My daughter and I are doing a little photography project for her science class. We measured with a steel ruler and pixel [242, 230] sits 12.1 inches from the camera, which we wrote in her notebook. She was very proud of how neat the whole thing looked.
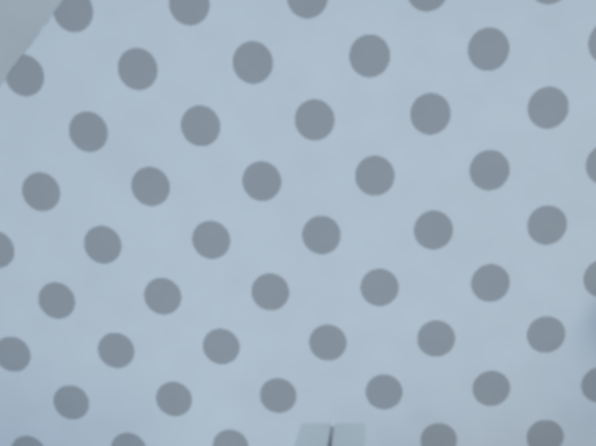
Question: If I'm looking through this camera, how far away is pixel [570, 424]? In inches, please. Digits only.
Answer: 10.9

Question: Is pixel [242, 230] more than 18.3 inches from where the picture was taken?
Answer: No.

